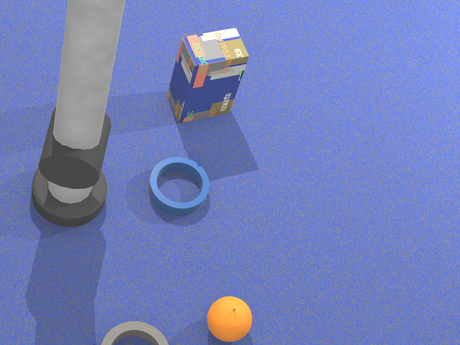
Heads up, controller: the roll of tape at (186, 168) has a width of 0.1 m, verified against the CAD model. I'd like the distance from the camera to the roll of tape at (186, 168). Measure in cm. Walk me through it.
Actual size = 10.0 cm (given)
Opposite edges: (150, 176), (206, 195)
Size in the image = sqrt((206 - 150)^2 + (195 - 176)^2) = 59 px
Focal length: about 1030 px
Distance = focal length * actual size / size in the image = 1030 * 10.0 / 59 = 174.6 cm
